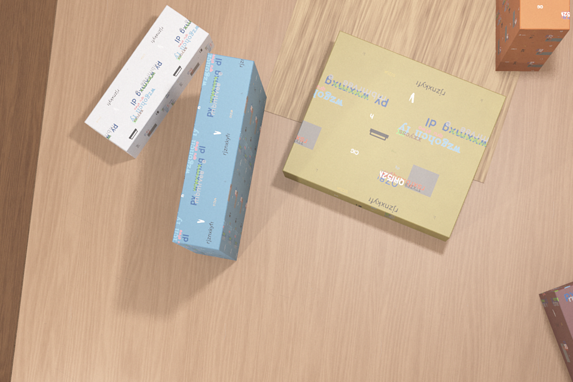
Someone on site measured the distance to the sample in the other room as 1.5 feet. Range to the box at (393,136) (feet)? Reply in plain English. The distance from the camera to the box at (393,136) is 6.5 feet.
